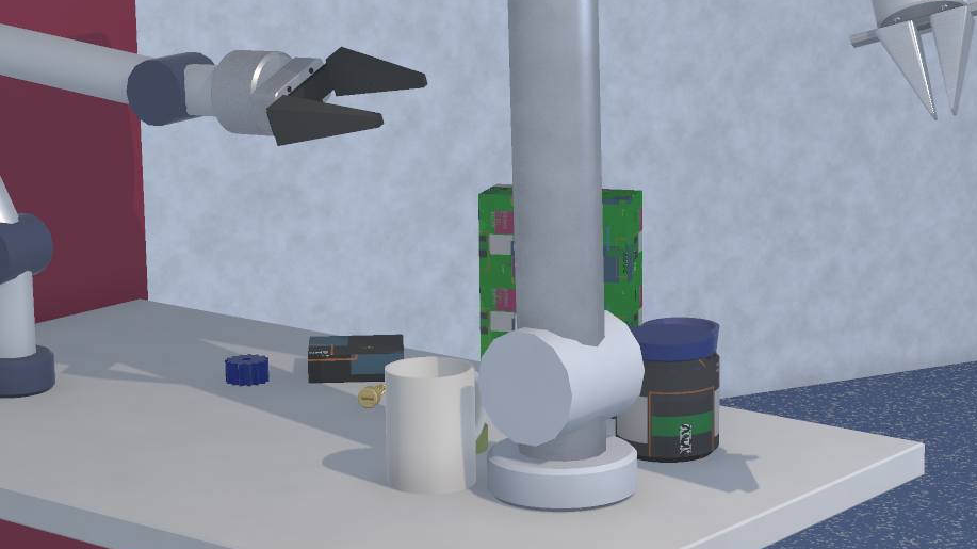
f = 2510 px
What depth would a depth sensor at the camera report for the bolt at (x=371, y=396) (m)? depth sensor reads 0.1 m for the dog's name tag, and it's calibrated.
About 2.28 m.

